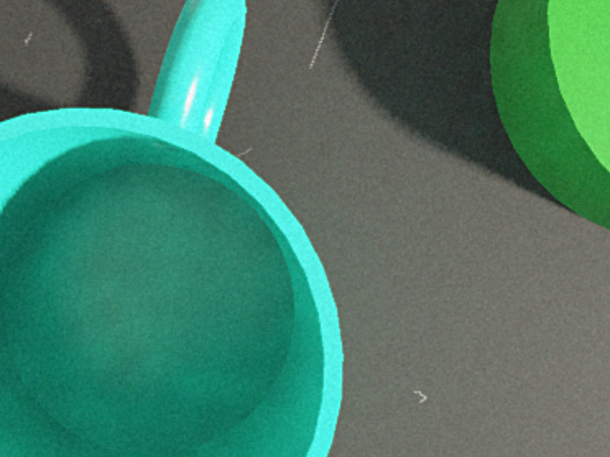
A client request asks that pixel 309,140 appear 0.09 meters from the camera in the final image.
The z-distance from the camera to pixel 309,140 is 0.25 meters.
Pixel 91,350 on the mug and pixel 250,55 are 0.09 meters apart.
